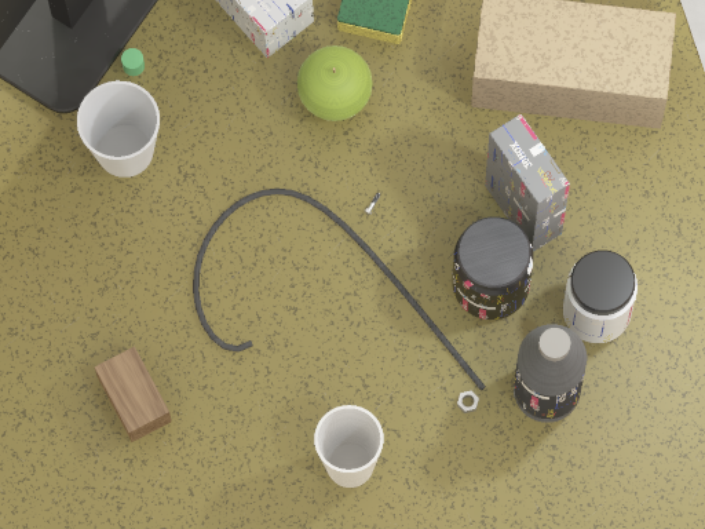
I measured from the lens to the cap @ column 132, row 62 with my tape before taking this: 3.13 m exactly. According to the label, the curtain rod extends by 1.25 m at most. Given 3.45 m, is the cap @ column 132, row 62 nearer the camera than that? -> yes
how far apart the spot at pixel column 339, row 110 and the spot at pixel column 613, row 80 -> 0.23 m
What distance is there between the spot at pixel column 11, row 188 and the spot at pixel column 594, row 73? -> 0.5 m
